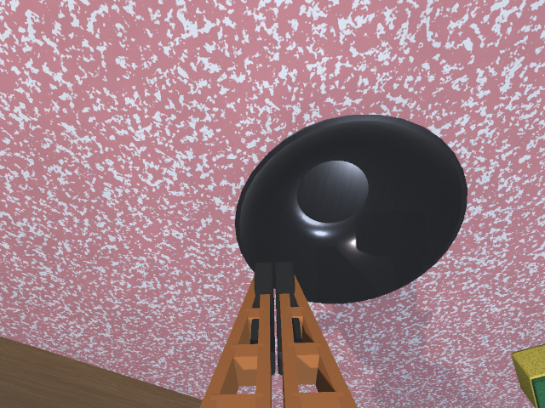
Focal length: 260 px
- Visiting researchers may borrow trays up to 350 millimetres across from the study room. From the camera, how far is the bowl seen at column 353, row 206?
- 218 millimetres.
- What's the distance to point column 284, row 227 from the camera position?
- 219 millimetres.
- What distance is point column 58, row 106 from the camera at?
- 181 millimetres.
